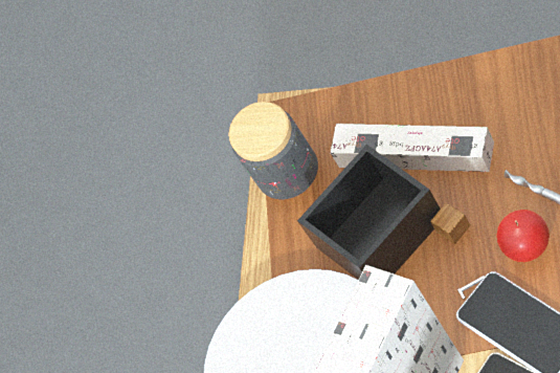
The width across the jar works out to 8 cm.
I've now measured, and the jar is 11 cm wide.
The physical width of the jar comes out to 11 cm.
